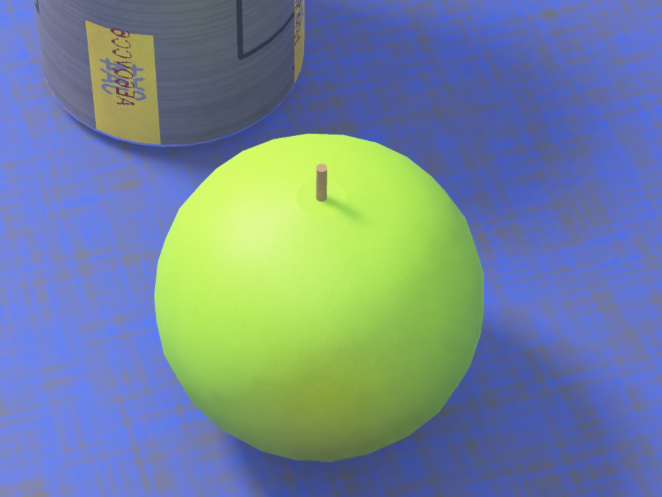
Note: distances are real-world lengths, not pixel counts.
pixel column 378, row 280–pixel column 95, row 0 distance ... 123 mm.
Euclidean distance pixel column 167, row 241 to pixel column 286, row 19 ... 97 mm.
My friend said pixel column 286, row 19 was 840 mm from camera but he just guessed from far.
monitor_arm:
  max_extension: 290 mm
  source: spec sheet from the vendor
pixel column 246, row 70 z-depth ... 590 mm.
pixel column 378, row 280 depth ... 494 mm.
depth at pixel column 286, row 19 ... 592 mm.
